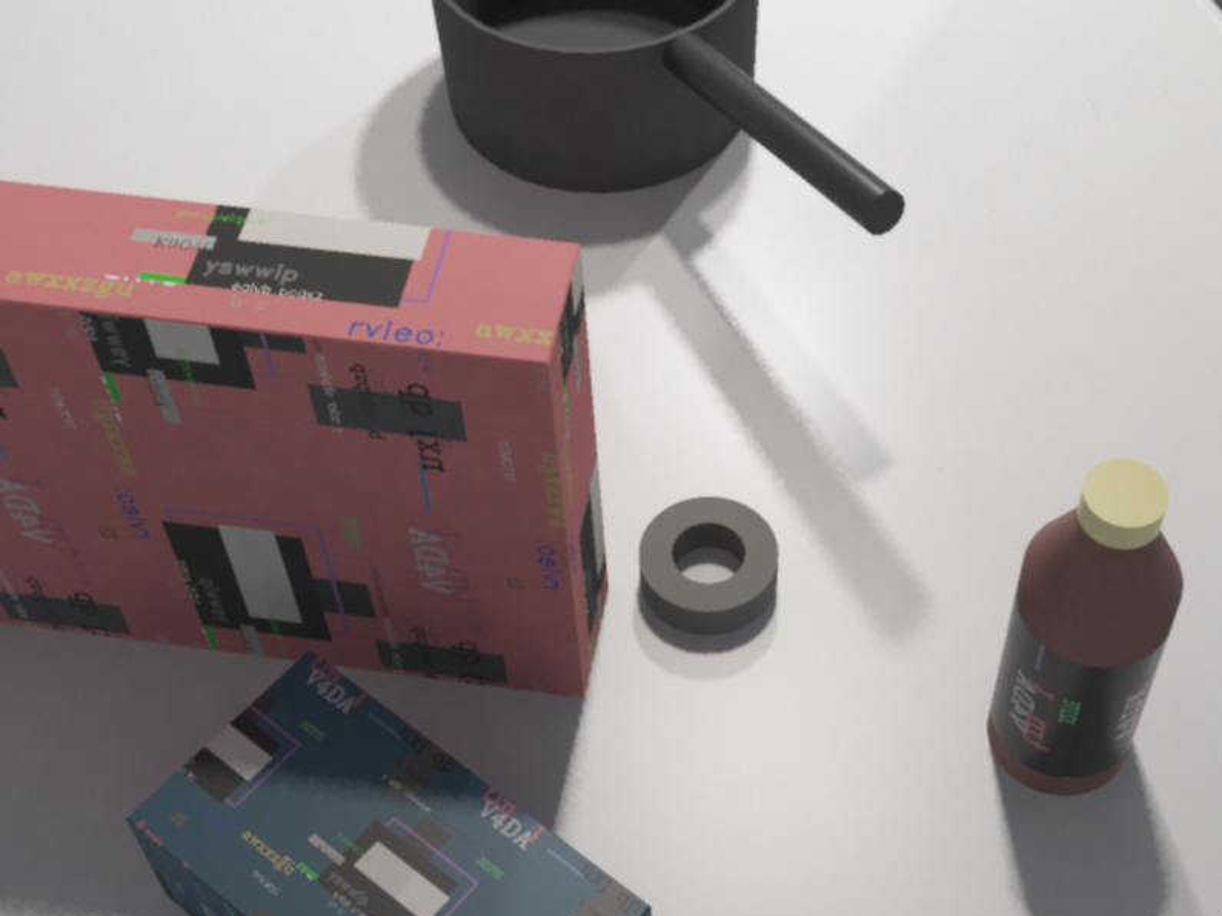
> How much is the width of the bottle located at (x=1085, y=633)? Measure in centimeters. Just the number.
5.8
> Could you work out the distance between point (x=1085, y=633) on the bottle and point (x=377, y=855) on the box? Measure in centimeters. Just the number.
26.7
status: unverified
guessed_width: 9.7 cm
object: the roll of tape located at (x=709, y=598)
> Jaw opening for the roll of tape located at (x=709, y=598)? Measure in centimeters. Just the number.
5.9
